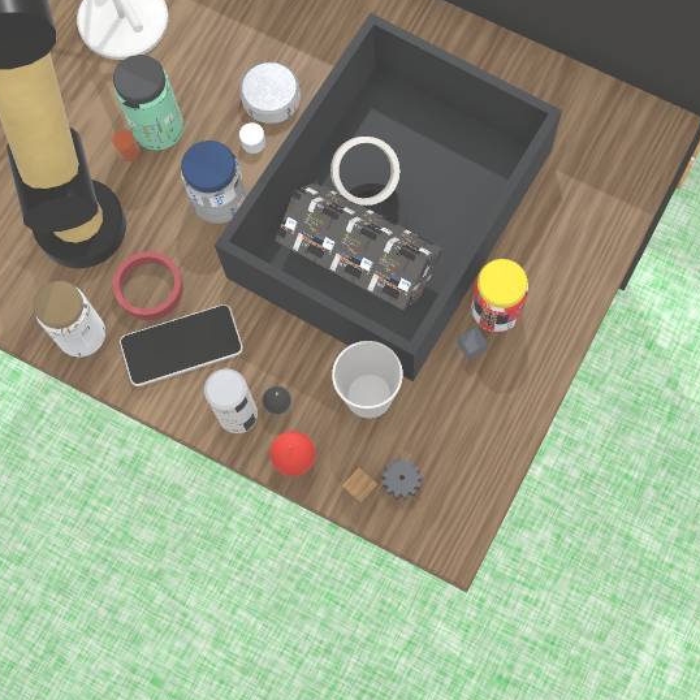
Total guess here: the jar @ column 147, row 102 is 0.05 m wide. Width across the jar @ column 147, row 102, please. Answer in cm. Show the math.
Depth ~ 166.6 cm
Opposite edges: (124, 112), (172, 92)
Size in the image = sqrt((172 - 124)**2 + (112 - 92)**2) = 52 px
Focal length ~ 1240 px
Actual size = depth * size in the image / focal length = 166.6 * 52 / 1240 = 7.0 cm
